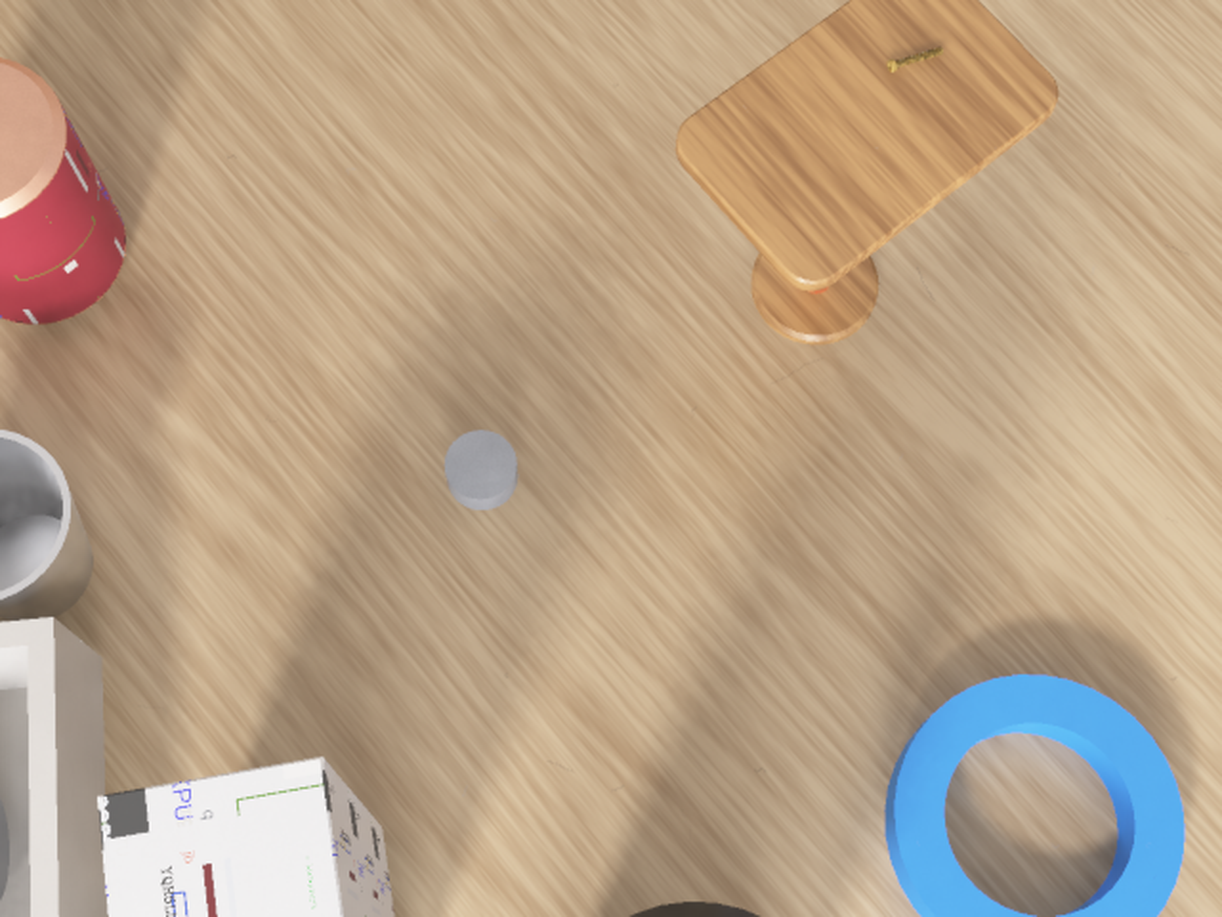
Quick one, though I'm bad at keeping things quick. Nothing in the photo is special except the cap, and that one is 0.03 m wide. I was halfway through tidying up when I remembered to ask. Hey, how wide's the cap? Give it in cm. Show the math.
Real size = 3.0 cm (given)
So the width is 3.0 cm.
